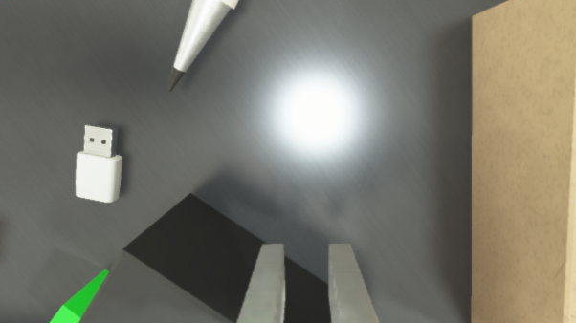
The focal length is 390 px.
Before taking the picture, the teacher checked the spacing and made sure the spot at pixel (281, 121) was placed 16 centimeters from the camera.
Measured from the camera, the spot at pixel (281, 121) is 16 centimeters away.
